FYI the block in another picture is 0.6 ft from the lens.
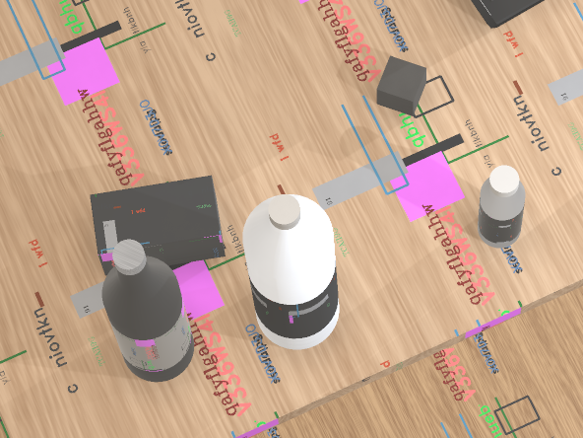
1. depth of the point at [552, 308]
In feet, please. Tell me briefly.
I'd say 10.8 ft.
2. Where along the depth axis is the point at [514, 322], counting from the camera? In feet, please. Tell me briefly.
Around 10.8 ft.
